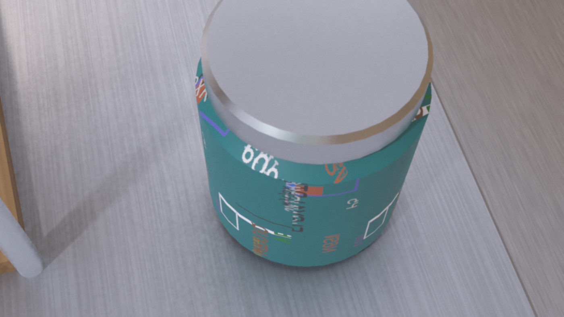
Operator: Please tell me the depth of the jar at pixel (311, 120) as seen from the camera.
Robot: about 20.4 cm
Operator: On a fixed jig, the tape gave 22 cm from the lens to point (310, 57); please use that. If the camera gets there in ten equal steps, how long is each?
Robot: 2.2 cm
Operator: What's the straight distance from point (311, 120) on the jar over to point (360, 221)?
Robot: about 6.1 cm
